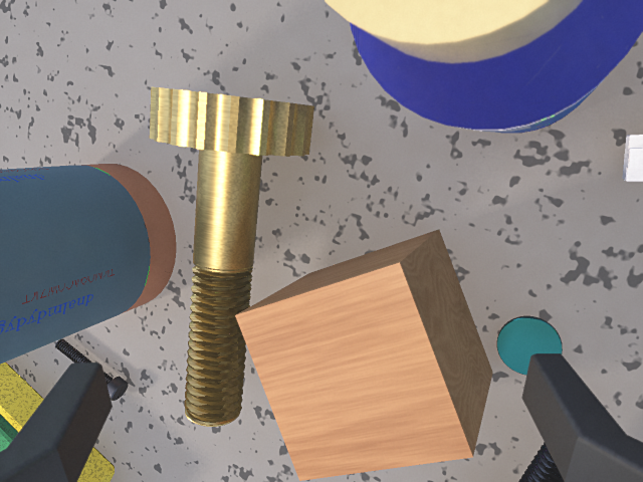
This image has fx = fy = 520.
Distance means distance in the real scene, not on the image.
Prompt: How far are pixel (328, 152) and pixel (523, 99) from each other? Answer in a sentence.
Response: They're about 10.9 centimeters apart.

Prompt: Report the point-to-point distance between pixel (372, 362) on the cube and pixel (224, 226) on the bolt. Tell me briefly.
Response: Around 6.1 centimeters, point to point.

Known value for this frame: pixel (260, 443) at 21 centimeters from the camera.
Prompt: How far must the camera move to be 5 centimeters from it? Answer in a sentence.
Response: That comes to 16 centimeters.

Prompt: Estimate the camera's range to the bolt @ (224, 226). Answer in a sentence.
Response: The camera is 15.9 centimeters from the bolt @ (224, 226).

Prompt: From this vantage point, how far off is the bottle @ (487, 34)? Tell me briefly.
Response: 4.5 centimeters from the camera.

